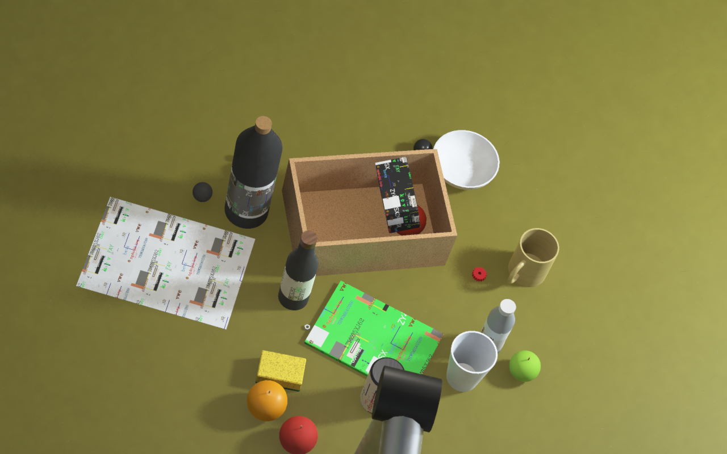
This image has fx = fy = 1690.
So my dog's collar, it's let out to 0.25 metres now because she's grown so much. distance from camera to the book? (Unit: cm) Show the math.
Physical size ≈ 22.6 cm
Opposite edges: (322, 312), (426, 366)
Size in the image = √((426 - 322)² + (366 - 312)²) = 117 px
Depth = focal length · physical size / size in the image = 1690 · 22.6 / 117 = 326.4 cm
